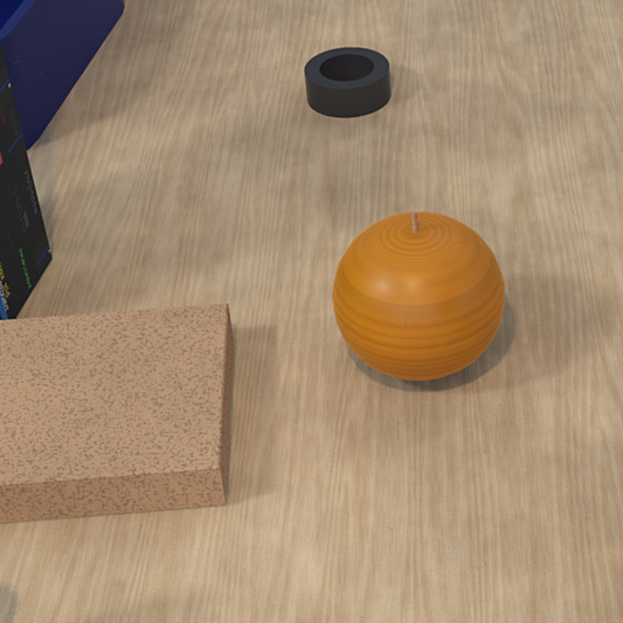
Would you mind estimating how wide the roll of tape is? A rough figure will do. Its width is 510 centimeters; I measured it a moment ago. About 5 centimeters, going by the photo. Is 510 centimeters a typo?
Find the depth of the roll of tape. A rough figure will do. Approx. 85 centimeters
